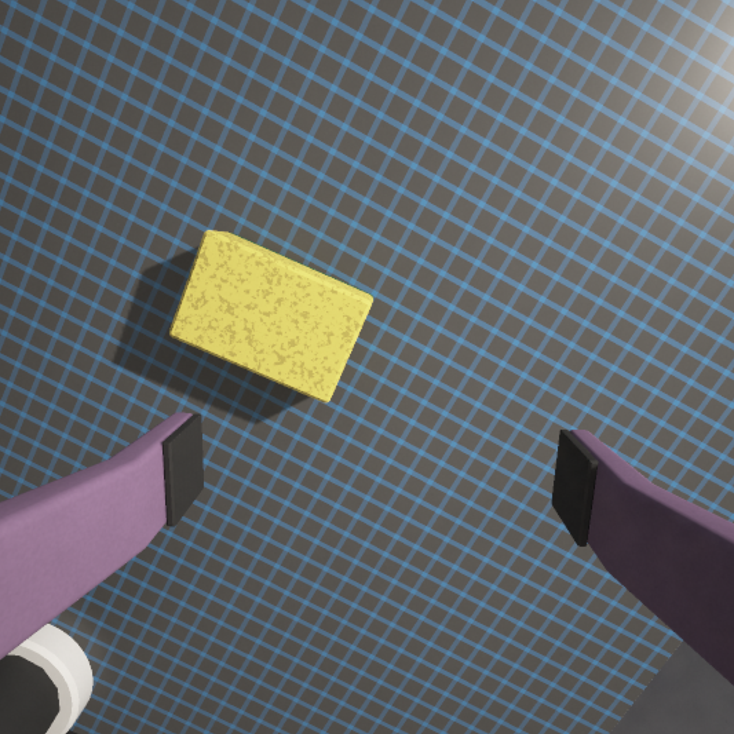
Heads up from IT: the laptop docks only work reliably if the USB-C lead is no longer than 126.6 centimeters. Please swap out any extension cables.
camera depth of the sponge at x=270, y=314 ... 27.5 centimeters
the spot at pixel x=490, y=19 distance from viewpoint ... 27.6 centimeters
